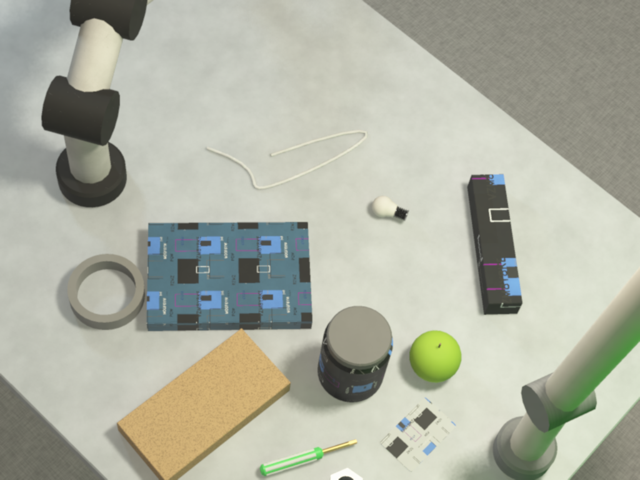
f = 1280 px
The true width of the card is 0.2ft.
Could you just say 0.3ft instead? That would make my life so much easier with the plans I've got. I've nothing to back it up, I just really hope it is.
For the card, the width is 0.2ft.
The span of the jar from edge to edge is 0.3ft.
